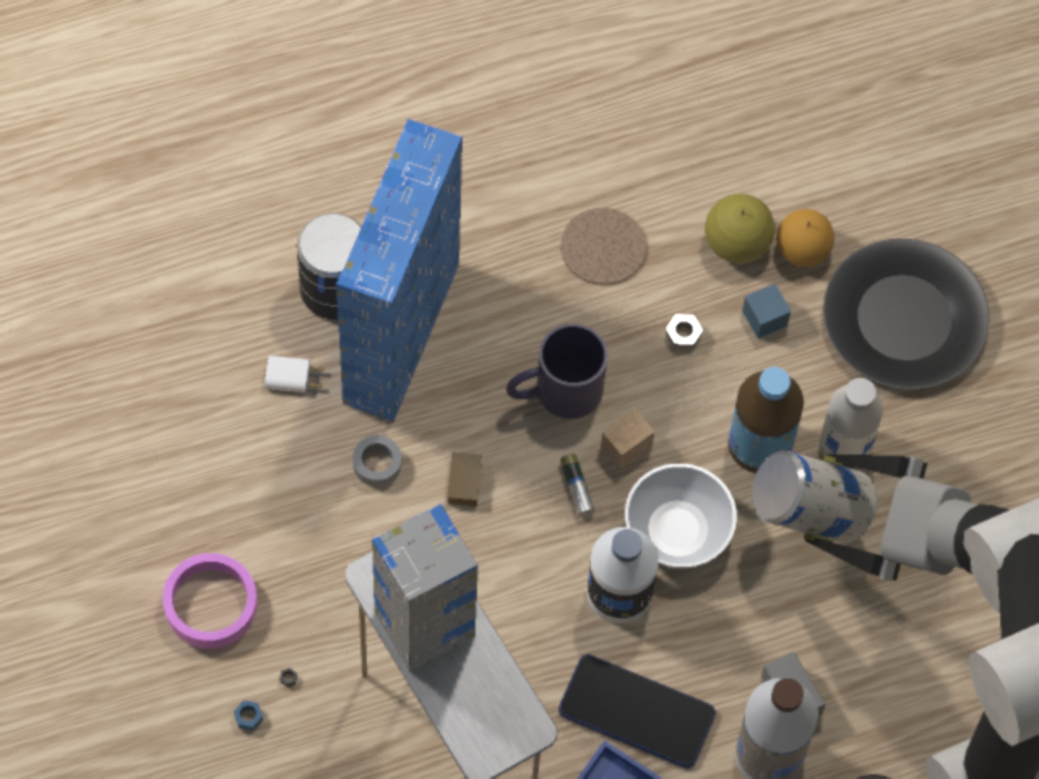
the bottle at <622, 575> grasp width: 0.06 m.
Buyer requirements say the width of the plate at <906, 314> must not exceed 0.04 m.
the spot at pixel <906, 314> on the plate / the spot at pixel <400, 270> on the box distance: 0.61 m.
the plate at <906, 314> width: 0.17 m.
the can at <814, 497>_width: 0.07 m.
